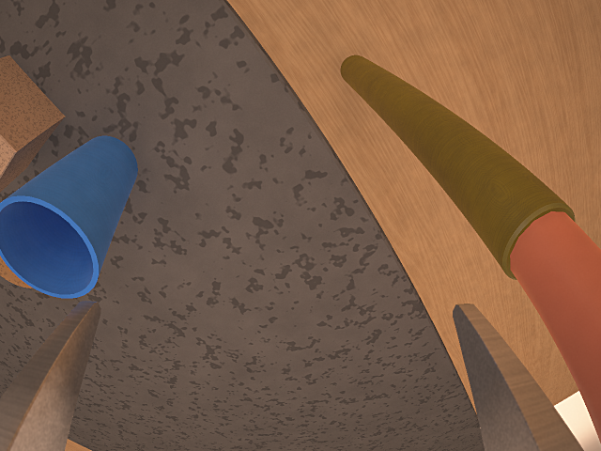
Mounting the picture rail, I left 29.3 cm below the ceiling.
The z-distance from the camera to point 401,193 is 117.7 cm.
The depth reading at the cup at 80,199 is 14.4 cm.
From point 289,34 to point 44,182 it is 88 cm.
